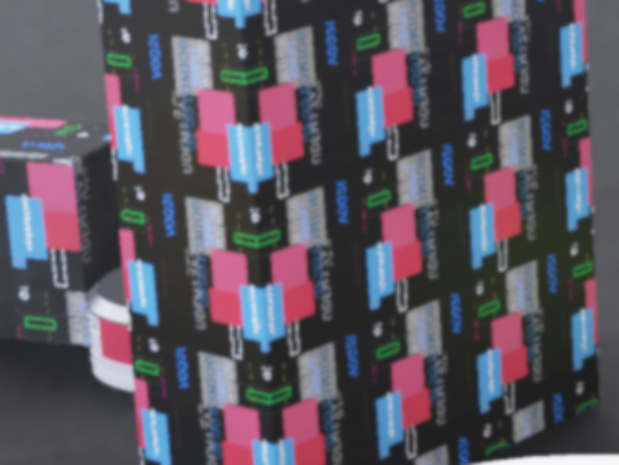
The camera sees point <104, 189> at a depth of 104 cm.
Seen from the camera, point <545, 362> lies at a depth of 92 cm.
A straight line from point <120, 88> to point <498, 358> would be 16 cm long.
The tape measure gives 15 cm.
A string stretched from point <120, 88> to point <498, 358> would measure 15 cm.
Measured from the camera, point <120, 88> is 76 cm away.
